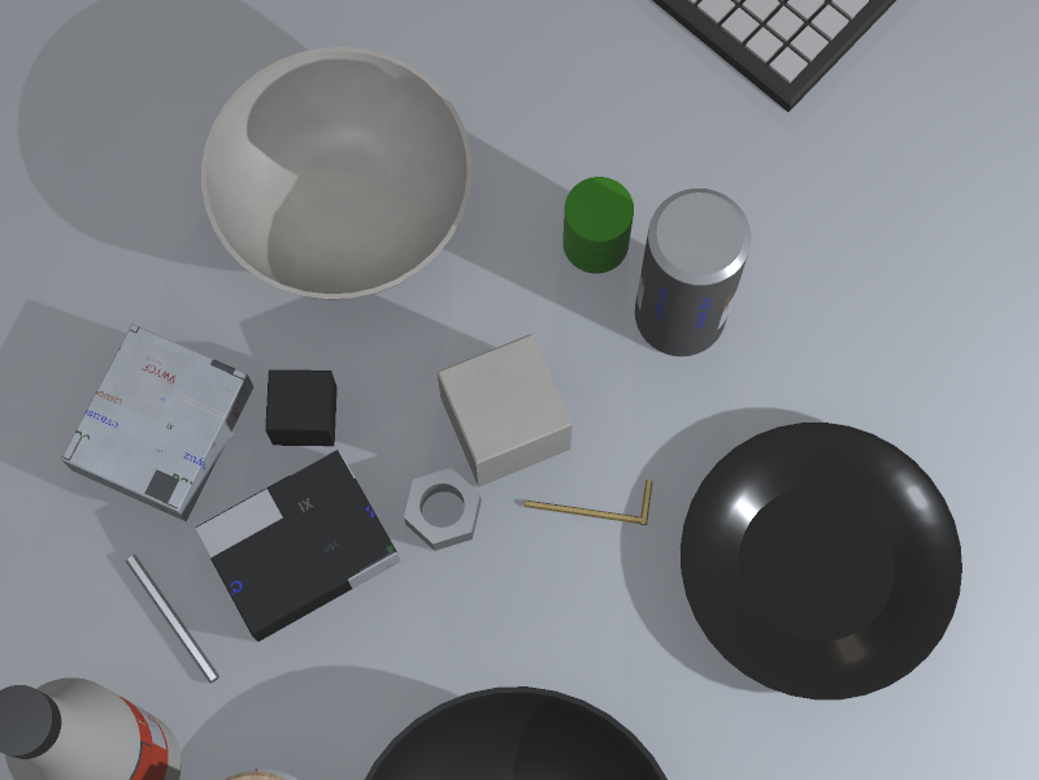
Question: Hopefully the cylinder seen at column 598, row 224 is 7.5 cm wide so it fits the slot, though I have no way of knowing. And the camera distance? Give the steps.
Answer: Real size ≈ 3.7 cm
Opposite edges: (563, 223), (629, 226)
Size in pixels = √((629 − 563)² + (226 − 223)²) = 66 px
Focal length ≈ 1890 px
Depth = focal length × real size / size in pixels = 1890 × 3.7 / 66 = 106.0 cm
